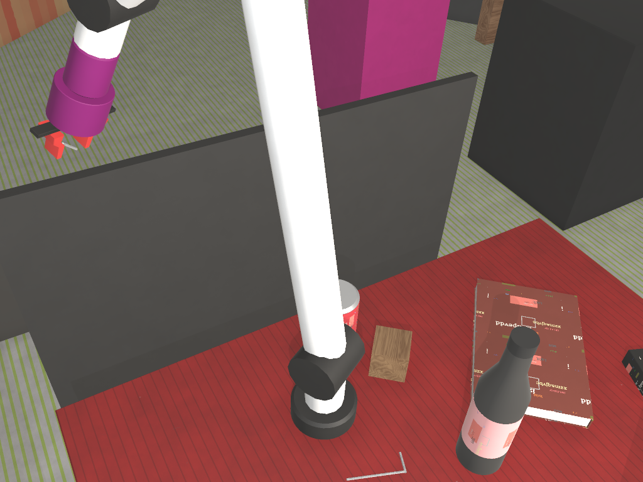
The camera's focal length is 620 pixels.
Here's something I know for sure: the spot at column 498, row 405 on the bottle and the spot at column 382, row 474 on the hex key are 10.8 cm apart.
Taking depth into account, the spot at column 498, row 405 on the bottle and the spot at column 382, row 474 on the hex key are 10.8 cm apart.
